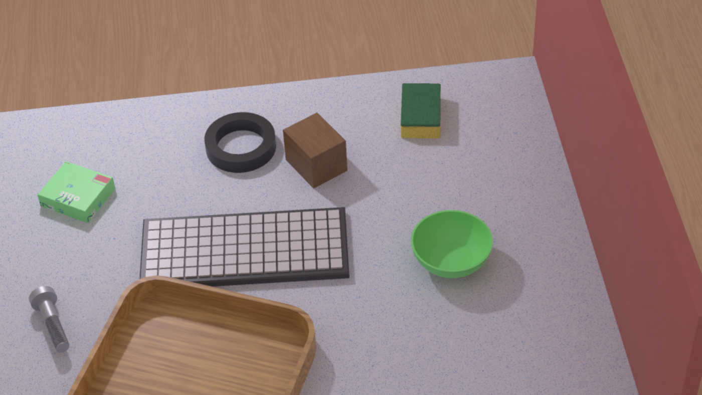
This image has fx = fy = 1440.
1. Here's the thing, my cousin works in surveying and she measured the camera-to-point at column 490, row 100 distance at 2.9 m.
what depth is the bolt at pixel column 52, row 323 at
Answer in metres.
2.51 m.
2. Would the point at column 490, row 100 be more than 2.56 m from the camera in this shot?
Yes.
